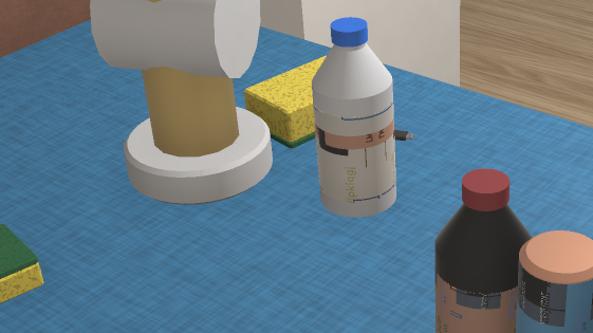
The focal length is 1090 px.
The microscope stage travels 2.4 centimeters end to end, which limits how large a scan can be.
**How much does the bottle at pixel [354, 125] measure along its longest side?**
Roughly 17.1 centimeters

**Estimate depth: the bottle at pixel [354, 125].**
Roughly 89.1 centimeters

